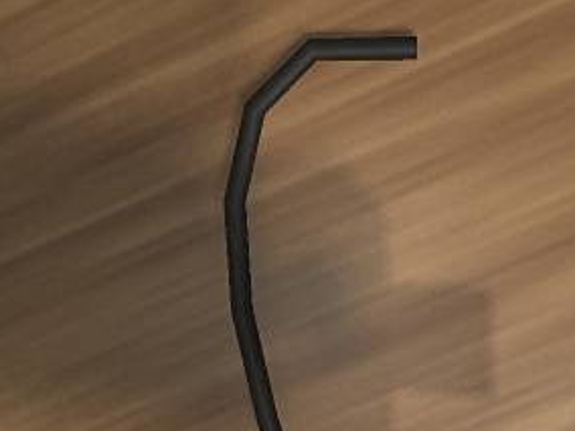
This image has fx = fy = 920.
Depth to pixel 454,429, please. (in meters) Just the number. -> 0.192
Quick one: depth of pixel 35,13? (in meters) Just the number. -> 0.196
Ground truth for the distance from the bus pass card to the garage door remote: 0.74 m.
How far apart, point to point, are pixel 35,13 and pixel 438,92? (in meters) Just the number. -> 0.084
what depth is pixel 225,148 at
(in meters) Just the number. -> 0.193
